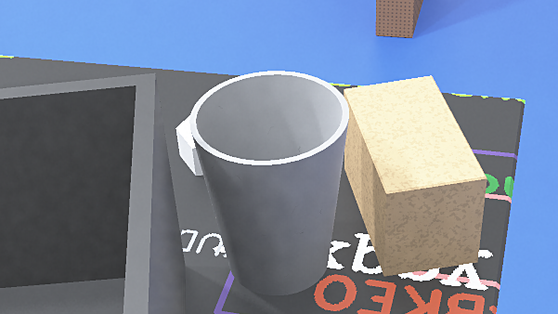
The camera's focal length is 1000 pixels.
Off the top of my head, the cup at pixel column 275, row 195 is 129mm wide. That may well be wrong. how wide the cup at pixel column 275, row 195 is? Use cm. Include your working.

Distance from the camera ≈ 45.9 cm
Endpoints: (211, 200), (341, 163)
Apparent size = √((341 − 211)² + (200 − 163)²) = 135 px
Actual size = distance from the camera × apparent size ÷ focal length = 45.9 × 135 ÷ 1000 = 6.2 cm
